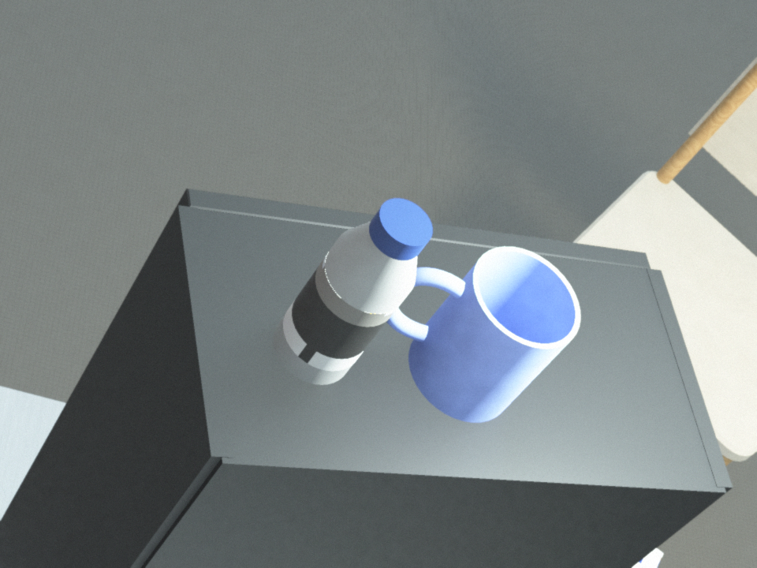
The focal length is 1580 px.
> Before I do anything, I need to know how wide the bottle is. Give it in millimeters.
About 47 millimetres
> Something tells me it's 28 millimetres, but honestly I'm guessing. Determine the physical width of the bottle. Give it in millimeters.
About 47 millimetres
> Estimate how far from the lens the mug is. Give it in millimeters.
About 862 millimetres
